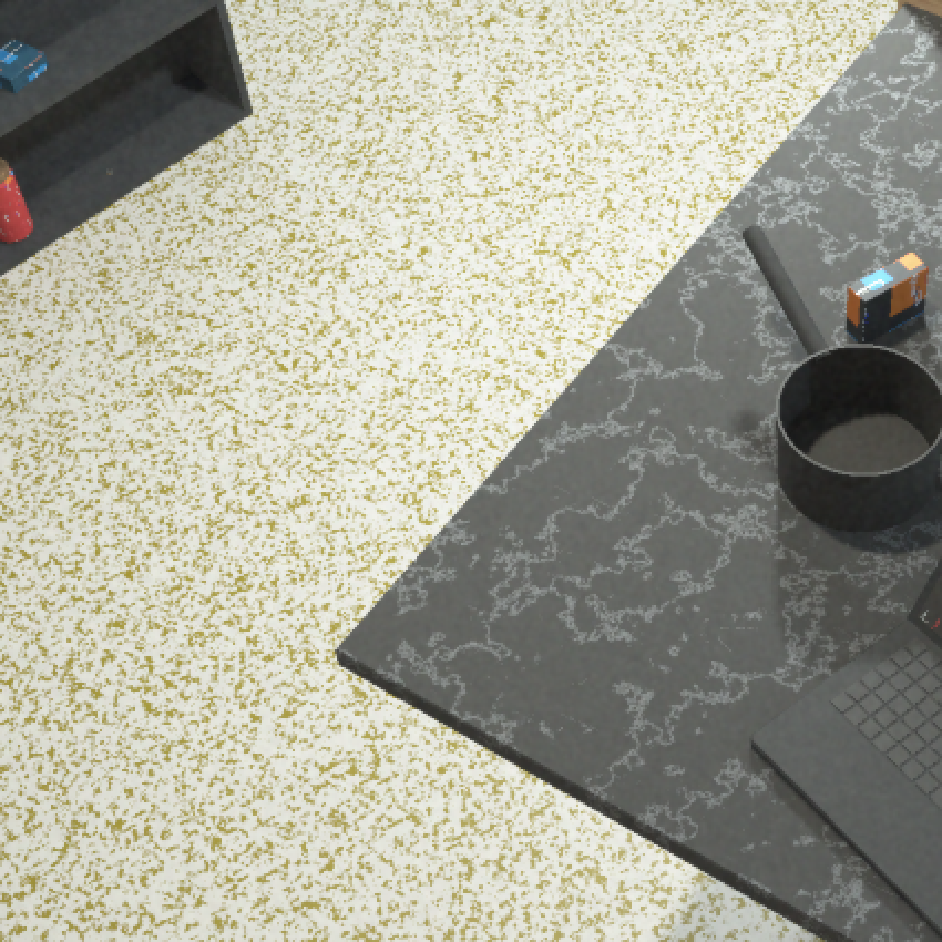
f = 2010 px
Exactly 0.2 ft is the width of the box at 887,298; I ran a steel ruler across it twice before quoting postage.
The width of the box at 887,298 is 0.2 ft.
